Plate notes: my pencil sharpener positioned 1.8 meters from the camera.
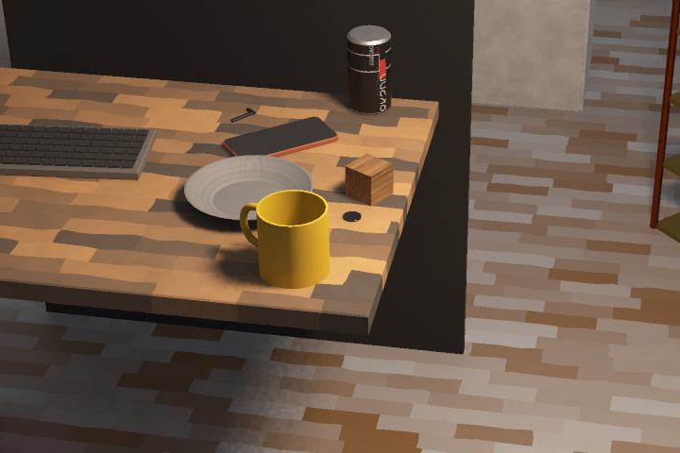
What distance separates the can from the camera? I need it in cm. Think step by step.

Real span ≈ 6.3 cm
Edges: (348, 70), (390, 70)
Span in the image = 390 − 348 = 42 px
Focal length ≈ 1550 px
Distance = focal length × real span ÷ span in the image = 1550 × 6.3 ÷ 42 = 232.5 cm
